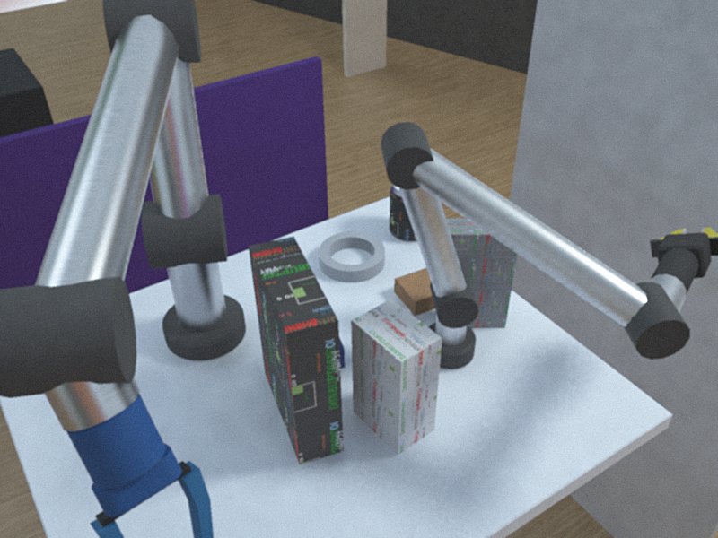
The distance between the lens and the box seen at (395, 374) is 81.6 cm.
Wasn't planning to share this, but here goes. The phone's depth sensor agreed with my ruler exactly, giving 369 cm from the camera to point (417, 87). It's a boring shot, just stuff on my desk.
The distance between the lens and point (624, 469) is 158.7 cm.
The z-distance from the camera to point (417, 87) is 369 cm.
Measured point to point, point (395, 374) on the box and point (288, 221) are 83.4 cm apart.
